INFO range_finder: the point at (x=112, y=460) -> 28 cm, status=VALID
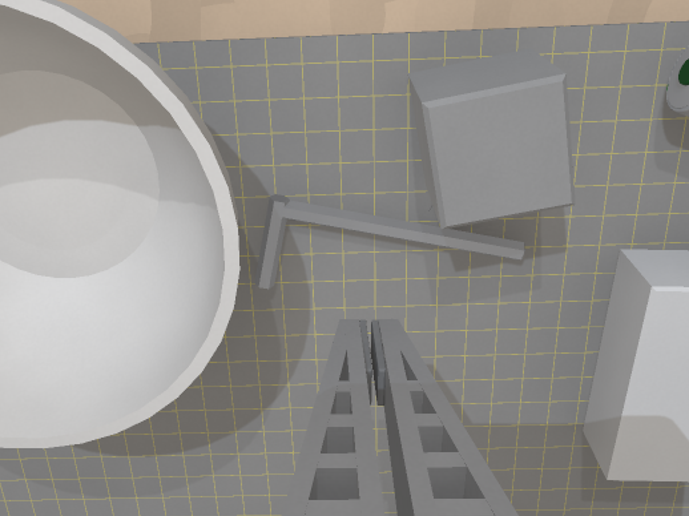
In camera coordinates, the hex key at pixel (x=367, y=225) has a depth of 23 cm.
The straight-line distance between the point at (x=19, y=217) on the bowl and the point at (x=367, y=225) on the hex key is 11.2 cm.
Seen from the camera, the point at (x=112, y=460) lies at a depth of 28 cm.
